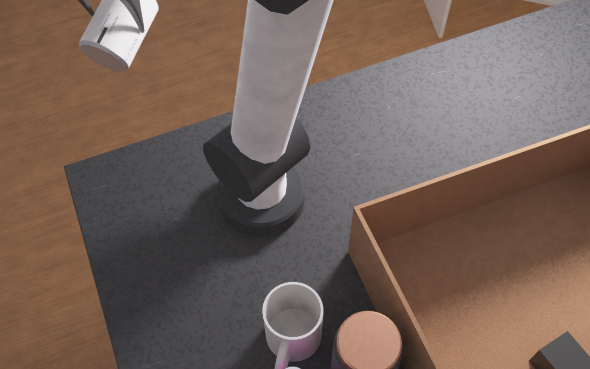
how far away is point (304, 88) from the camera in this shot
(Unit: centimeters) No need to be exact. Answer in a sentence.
The depth of point (304, 88) is 65 cm.

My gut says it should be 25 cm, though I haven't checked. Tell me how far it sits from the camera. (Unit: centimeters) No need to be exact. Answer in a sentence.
The depth of point (304, 88) is 65 cm.

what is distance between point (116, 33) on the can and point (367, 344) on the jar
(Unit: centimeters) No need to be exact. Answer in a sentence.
In the real scene, point (116, 33) on the can and point (367, 344) on the jar are separated by 53 cm, point to point.

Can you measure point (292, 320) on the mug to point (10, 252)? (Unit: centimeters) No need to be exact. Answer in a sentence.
The Euclidean distance from point (292, 320) on the mug to point (10, 252) measures 141 cm.

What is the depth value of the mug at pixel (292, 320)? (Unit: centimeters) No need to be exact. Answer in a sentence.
Relative to the camera, the mug at pixel (292, 320) sits at a depth of 82 cm.

